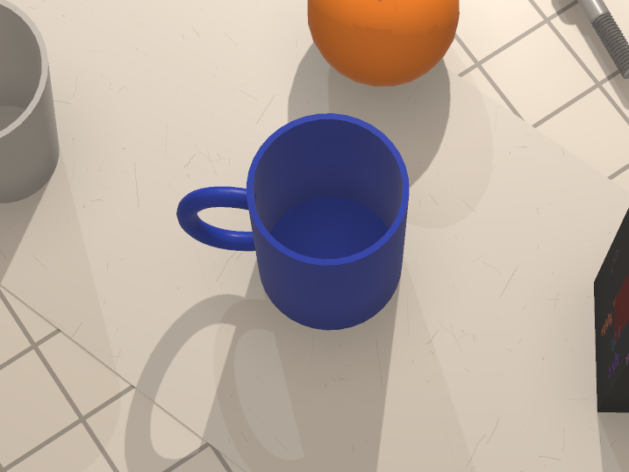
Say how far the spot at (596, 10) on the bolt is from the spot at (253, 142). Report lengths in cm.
19.7cm.

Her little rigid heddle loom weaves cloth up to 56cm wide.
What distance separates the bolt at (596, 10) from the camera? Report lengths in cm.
86.3cm.

